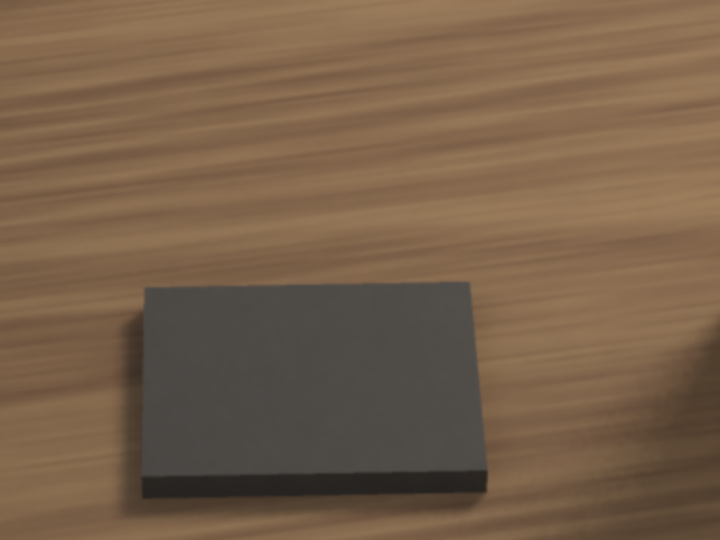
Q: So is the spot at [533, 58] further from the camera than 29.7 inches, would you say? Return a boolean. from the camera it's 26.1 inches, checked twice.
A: False
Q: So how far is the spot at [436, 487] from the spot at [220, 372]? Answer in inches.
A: 1.3
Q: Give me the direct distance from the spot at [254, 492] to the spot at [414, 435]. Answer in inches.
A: 0.8
